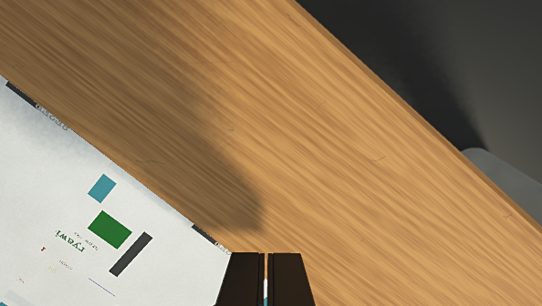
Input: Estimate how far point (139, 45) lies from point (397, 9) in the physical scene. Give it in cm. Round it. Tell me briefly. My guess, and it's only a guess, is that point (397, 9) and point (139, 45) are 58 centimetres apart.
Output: Close to 68 centimetres.
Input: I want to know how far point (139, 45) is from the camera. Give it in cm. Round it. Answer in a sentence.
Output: It's 11 centimetres away.
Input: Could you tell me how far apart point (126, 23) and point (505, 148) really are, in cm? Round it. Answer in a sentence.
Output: I get 84 centimetres.
